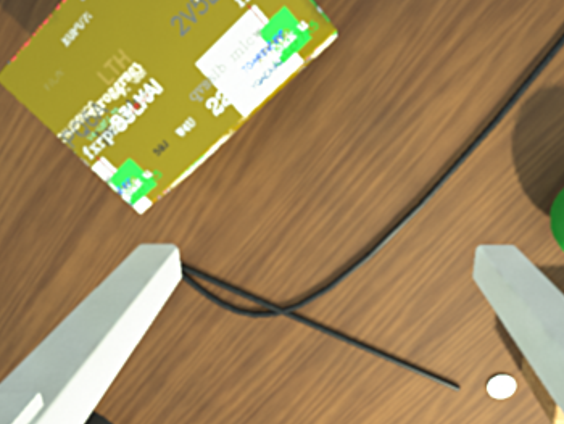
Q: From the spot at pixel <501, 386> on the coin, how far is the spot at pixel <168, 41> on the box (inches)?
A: Around 12.6 inches, point to point.
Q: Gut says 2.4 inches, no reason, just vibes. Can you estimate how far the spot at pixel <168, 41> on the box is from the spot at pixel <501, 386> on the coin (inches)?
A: That's roughly 12.6 inches.
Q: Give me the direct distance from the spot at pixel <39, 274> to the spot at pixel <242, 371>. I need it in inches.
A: That's roughly 6.3 inches.
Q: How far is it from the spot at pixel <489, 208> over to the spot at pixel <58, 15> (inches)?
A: About 10.2 inches.
